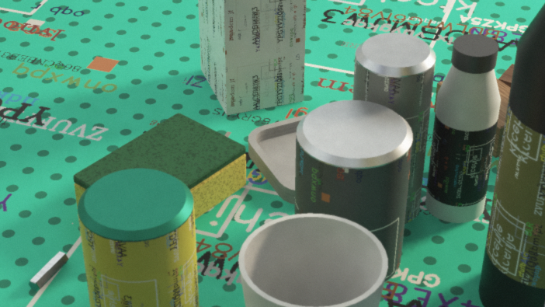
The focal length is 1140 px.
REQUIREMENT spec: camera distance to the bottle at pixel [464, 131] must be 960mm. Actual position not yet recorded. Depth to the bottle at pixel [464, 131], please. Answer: 773mm.
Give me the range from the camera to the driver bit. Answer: 772mm.
